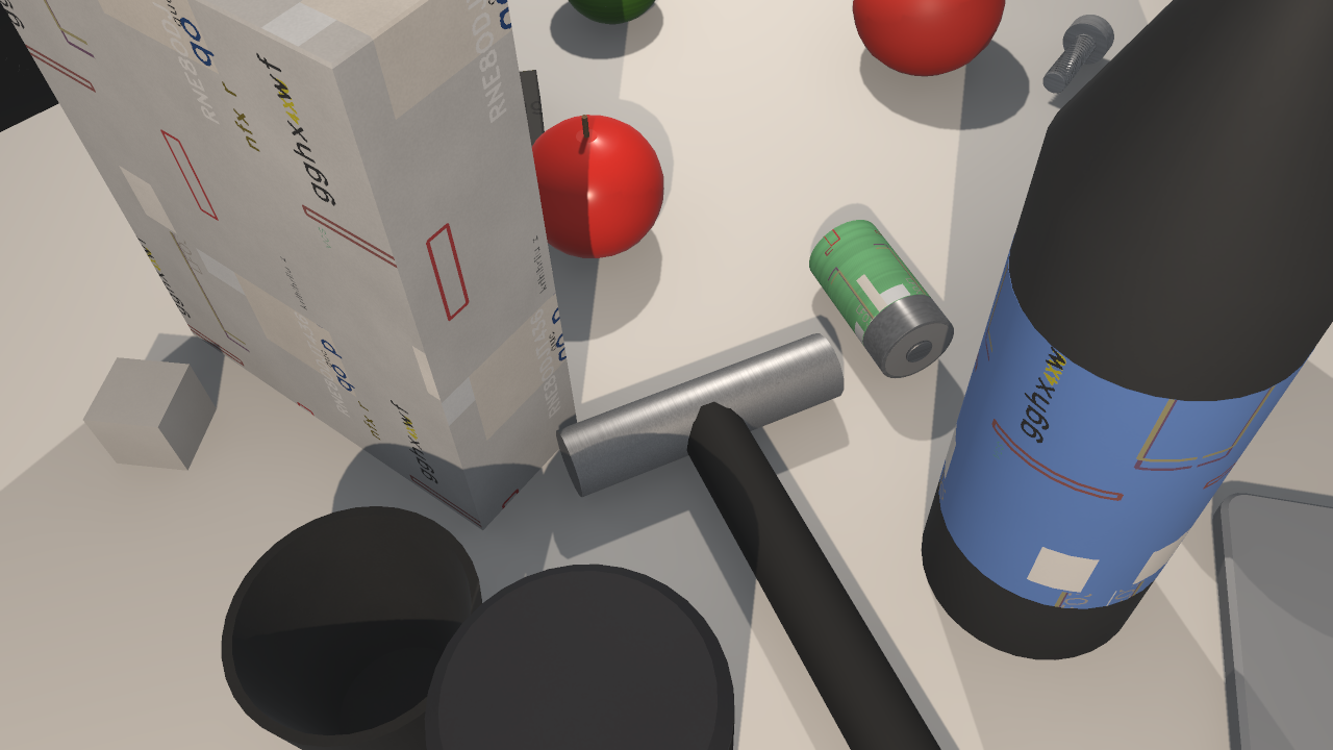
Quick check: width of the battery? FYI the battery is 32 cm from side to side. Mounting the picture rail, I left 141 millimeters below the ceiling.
32 cm can't be right. It looks like about 32 millimeters.
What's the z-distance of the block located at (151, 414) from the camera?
418 millimeters
